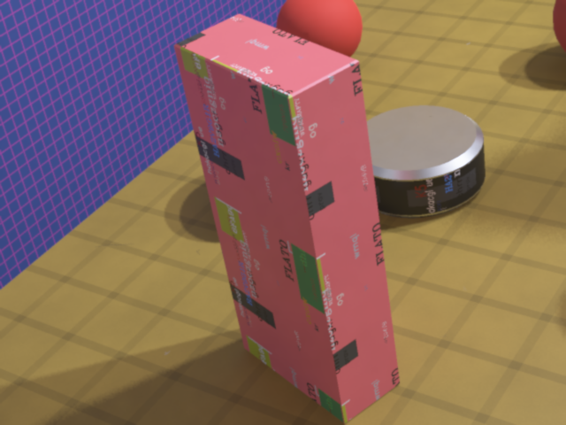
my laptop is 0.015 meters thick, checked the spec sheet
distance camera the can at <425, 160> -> Approximately 0.643 meters.
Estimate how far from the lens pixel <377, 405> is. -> It's 0.532 meters away.
